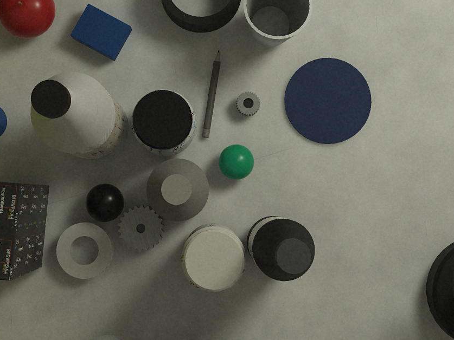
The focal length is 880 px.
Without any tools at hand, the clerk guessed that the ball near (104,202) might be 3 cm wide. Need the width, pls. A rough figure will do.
around 4 cm
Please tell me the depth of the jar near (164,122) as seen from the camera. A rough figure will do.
around 91 cm
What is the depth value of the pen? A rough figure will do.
around 100 cm
